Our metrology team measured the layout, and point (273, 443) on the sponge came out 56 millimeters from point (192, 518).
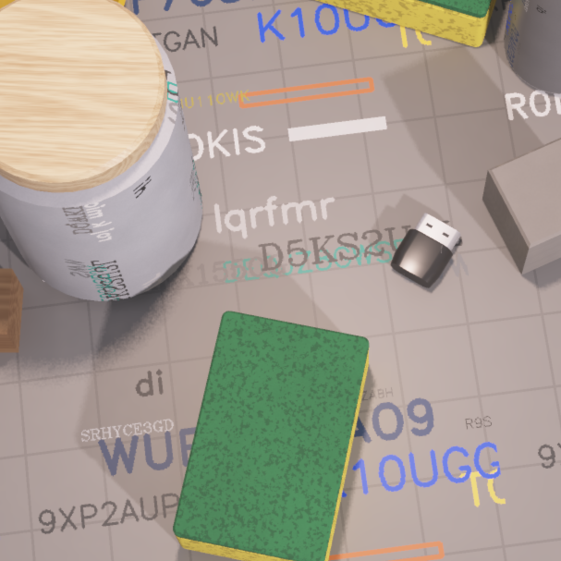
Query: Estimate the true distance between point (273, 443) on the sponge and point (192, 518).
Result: 56 millimeters.
